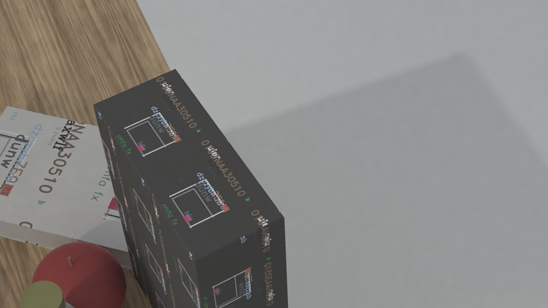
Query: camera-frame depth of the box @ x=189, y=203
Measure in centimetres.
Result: 71.2 cm
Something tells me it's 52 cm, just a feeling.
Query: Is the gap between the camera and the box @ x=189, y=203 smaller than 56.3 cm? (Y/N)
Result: N
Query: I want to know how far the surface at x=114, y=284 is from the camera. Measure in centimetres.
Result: 87.6 cm
